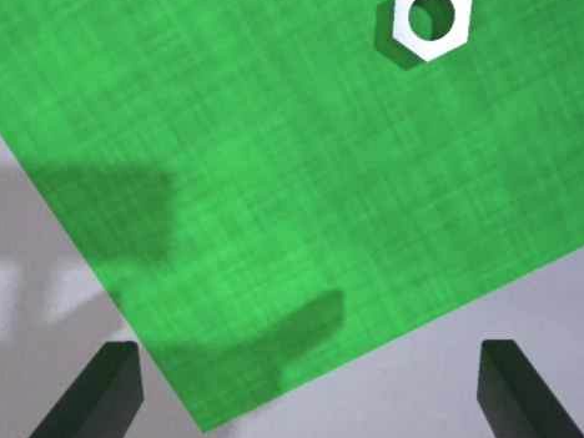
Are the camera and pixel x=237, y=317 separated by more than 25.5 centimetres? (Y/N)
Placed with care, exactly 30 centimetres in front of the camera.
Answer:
Y
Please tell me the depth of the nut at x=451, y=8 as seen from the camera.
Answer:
24.8 centimetres
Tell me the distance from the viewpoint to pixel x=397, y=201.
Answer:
28.3 centimetres
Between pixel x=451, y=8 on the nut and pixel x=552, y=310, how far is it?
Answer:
17.6 centimetres
